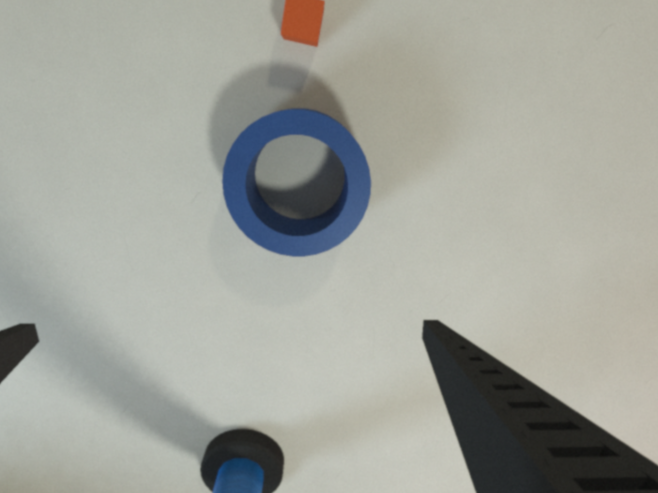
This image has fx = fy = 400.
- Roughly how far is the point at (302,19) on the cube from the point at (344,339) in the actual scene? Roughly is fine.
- 28 cm
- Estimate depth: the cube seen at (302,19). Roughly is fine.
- 28 cm
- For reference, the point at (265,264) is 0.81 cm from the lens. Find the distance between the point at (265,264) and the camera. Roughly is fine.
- It looks closer to 37 cm, so I'd double-check that 0.81 cm.
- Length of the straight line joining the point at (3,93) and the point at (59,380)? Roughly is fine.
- 28 cm
